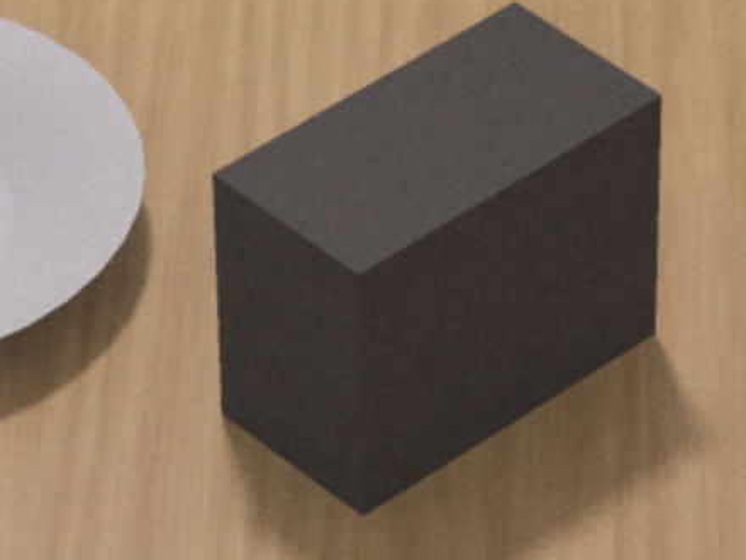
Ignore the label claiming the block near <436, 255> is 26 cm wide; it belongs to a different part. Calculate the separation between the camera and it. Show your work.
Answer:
Physical size ≈ 12.7 cm
Edge pixels: (220, 387), (660, 111)
Size in the image = √((660 − 220)² + (387 − 111)²) = 519 px
Focal length ≈ 5640 px
Distance from the camera = focal length × physical size ÷ size in the image = 5640 × 12.7 ÷ 519 = 138.0 cm
